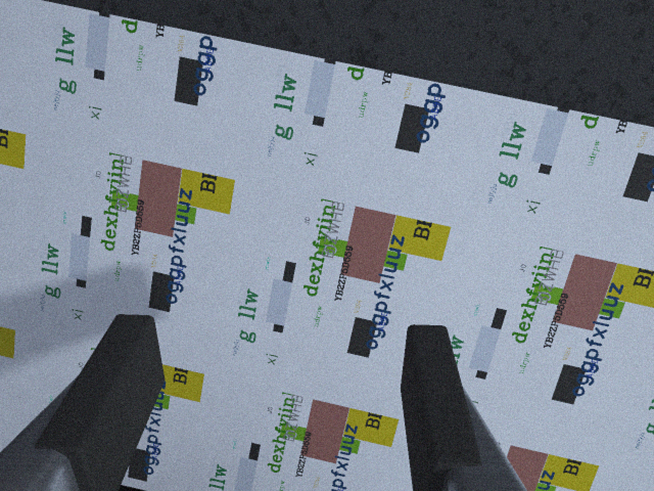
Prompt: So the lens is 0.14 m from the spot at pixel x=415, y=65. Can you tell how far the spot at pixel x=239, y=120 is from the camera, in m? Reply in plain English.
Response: 0.125 m from the camera.

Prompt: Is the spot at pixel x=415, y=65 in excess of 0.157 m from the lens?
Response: no

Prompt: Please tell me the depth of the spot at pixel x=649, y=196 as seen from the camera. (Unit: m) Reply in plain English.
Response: It's 0.12 m away.

